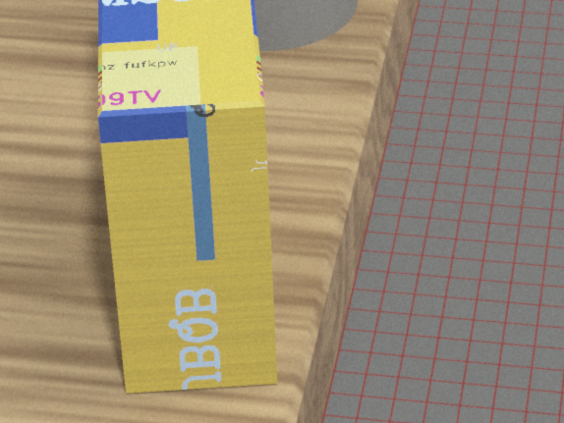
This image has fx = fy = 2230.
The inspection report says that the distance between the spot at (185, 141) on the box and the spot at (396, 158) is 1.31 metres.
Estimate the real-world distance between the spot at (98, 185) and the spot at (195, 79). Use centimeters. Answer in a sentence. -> Taking depth into account, the spot at (98, 185) and the spot at (195, 79) are 10.1 cm apart.
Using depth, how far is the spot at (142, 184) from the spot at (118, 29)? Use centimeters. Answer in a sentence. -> From the spot at (142, 184) to the spot at (118, 29) it is 3.4 cm.
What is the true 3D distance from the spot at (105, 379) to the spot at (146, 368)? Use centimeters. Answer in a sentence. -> The distance from the spot at (105, 379) to the spot at (146, 368) is 1.3 cm.
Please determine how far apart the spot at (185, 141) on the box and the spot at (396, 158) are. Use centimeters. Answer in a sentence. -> The direct distance between the spot at (185, 141) on the box and the spot at (396, 158) works out to 131 cm.
